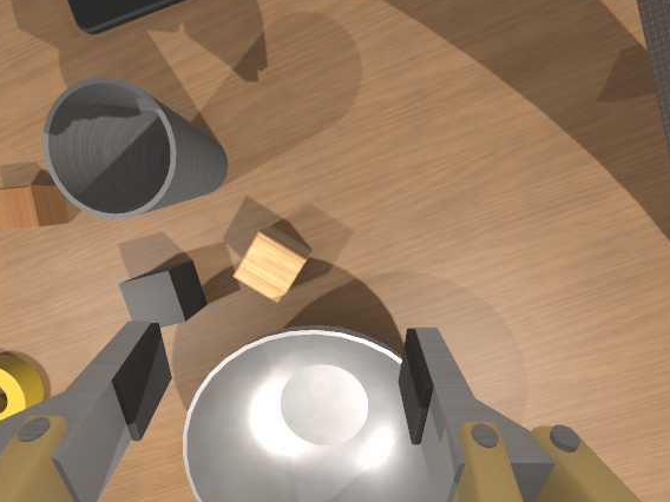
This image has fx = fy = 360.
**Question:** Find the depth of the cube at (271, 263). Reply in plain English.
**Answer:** I'd estimate 26 cm.

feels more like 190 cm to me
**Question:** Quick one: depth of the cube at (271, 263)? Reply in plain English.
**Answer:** Somewhere near 26 cm.

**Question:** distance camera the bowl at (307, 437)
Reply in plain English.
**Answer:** The bowl at (307, 437) sits about 32.4 cm away.

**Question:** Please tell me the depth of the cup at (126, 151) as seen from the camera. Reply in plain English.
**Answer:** About 24.2 cm from the camera.

